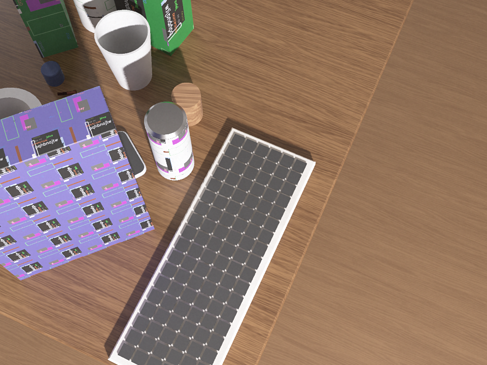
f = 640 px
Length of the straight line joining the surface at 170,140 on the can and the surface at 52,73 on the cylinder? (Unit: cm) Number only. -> 26.6
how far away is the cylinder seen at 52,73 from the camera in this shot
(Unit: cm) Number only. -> 94.1
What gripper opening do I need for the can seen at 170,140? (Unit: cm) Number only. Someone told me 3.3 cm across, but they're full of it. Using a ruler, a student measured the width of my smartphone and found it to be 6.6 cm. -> 5
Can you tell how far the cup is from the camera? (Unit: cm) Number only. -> 93.8
